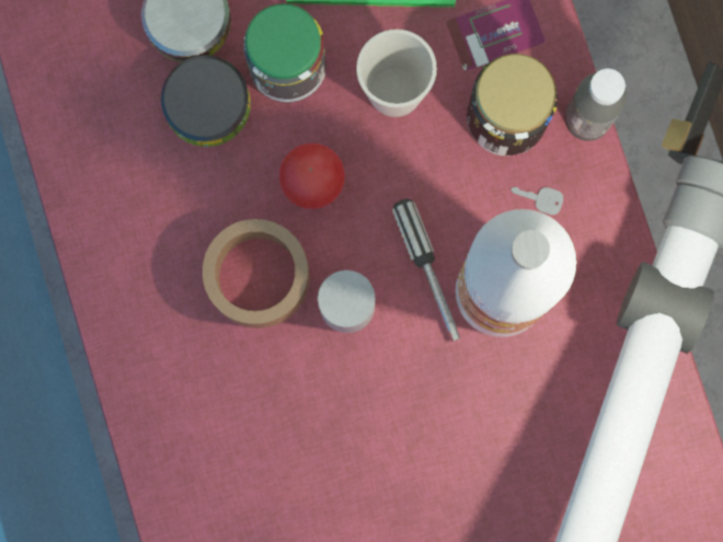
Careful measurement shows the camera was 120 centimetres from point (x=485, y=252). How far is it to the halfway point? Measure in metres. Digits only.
0.6
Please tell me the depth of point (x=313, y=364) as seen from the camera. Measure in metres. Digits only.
1.41
